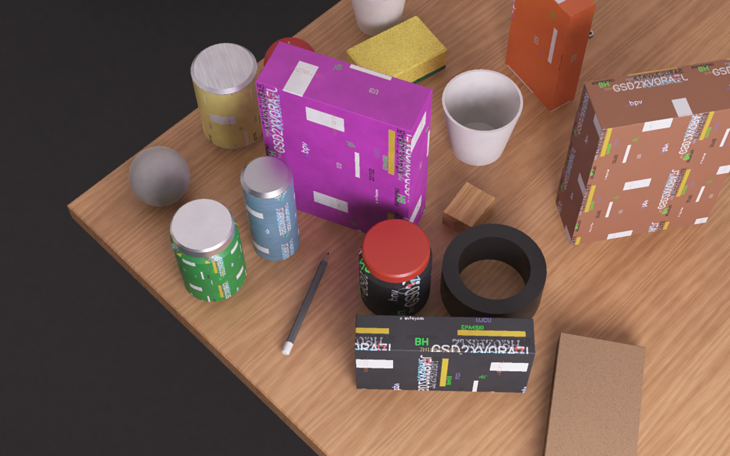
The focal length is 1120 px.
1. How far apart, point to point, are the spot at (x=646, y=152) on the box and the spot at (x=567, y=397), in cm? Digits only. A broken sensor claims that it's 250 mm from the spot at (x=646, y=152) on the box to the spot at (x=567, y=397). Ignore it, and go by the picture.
25.6
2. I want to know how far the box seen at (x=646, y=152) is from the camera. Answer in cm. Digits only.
111.5
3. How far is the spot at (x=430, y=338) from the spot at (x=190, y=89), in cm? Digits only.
136.8
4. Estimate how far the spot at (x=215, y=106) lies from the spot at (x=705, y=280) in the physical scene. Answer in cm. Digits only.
57.1
